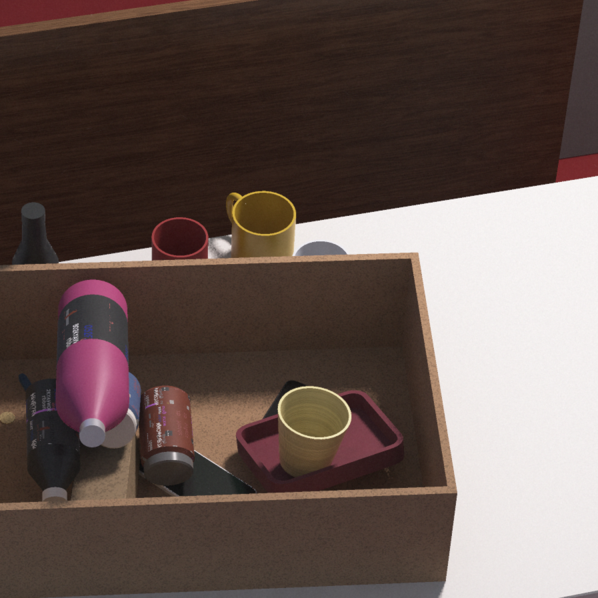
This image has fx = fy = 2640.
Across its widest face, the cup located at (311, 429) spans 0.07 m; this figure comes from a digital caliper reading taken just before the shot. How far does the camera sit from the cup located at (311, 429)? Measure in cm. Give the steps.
Real size ≈ 7.0 cm (from the question)
Edges: (279, 431), (345, 431)
Apparent size = 345 - 279 = 66 px
Distance = focal length × real size / apparent size = 2640 × 7.0 / 66 = 280.0 cm
